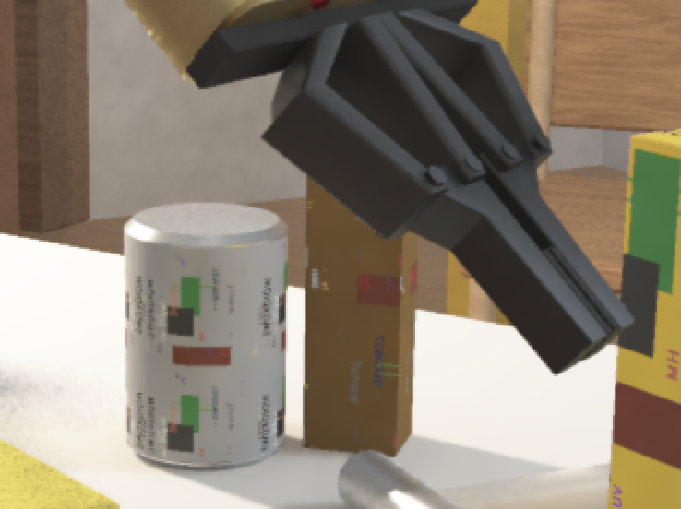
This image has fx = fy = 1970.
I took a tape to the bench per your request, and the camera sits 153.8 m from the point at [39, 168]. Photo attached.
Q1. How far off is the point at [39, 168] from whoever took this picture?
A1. It looks closer to 153.8 in, so I'd double-check that 153.8 m.

